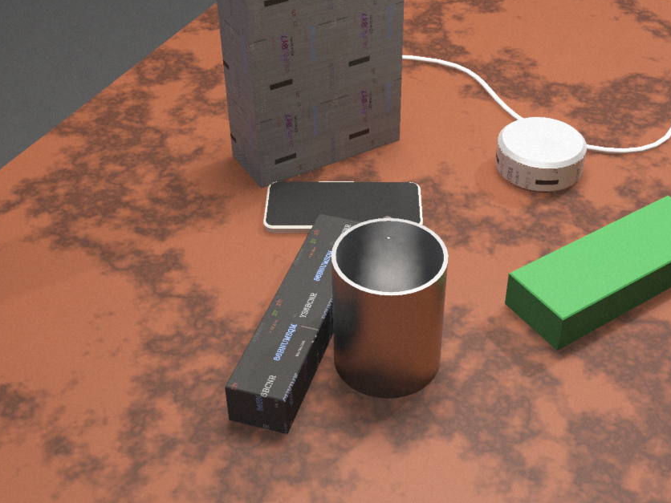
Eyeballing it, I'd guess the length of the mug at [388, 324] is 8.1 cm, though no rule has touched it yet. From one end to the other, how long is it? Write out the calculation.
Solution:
Depth ≈ 70.2 cm
Edge pixels: (389, 217), (389, 398)
Size in the image = 398 - 217 = 181 px
Focal length ≈ 950 px
Physical size = depth * size in the image / focal length = 70.2 * 181 / 950 = 13.4 cm
